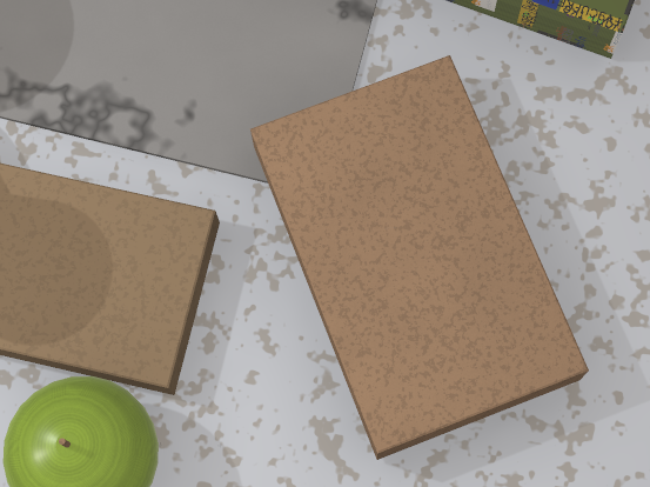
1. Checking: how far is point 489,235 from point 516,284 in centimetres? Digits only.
2.3
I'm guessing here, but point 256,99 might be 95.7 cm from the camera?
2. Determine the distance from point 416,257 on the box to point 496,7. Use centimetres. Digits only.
12.7
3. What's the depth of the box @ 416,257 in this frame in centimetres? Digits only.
59
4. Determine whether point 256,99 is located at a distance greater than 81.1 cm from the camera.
No
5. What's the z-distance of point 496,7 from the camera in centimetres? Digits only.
63.4
